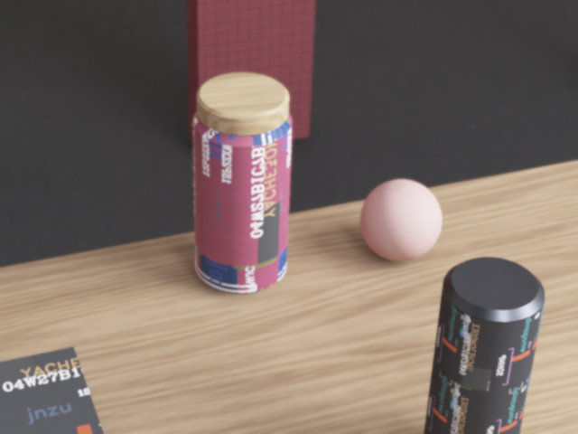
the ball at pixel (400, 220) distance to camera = 86 cm
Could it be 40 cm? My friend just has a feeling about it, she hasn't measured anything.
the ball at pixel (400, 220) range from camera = 86 cm
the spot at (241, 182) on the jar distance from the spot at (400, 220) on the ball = 12 cm
